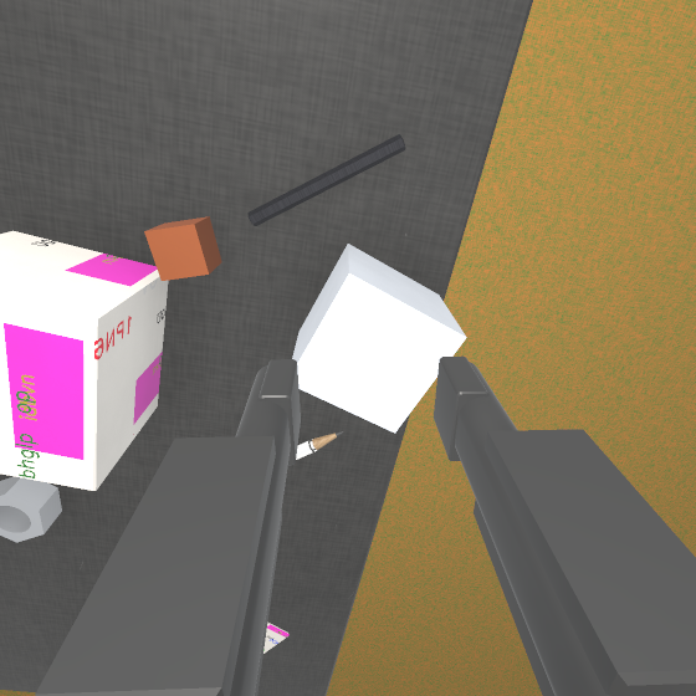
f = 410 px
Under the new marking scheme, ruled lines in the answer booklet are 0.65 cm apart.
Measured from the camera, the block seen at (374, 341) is 17.8 cm away.
